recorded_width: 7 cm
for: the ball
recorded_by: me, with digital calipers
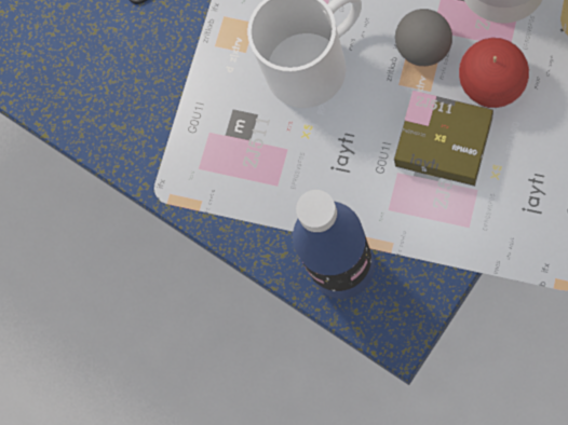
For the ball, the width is 7 cm.
